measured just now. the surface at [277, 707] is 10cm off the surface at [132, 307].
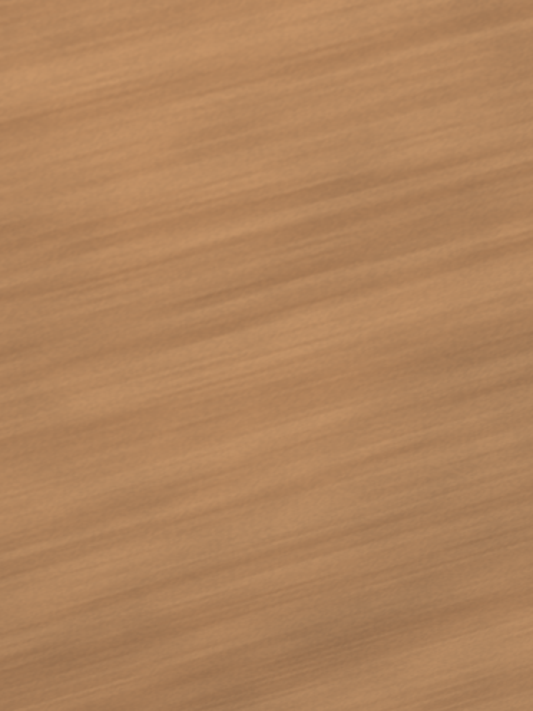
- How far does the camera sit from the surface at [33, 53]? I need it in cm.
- That's 41 centimetres.
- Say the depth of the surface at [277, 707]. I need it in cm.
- 53.3 centimetres from the camera.
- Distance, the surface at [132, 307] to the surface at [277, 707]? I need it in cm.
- It's 10 centimetres, as stated.
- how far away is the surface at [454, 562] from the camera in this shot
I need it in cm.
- The depth is 52 centimetres.
